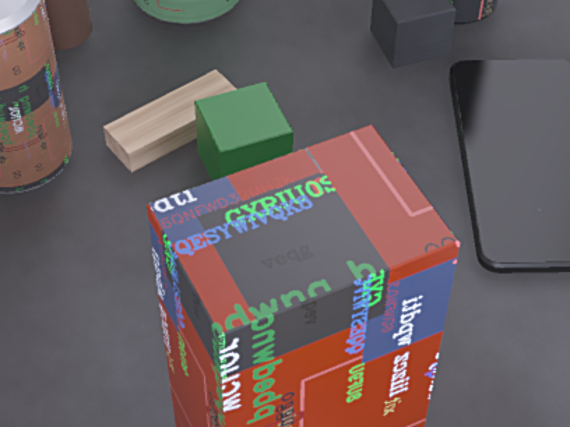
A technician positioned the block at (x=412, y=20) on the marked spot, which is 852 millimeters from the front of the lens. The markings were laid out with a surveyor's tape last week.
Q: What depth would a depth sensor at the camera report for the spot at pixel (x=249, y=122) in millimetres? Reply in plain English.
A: It's 776 millimeters away.
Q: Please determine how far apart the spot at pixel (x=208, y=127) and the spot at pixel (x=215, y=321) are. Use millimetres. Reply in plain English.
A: I get 299 millimeters.
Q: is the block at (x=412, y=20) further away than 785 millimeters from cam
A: yes
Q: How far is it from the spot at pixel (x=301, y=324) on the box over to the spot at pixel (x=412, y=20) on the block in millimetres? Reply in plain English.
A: Straight line: 397 millimeters.
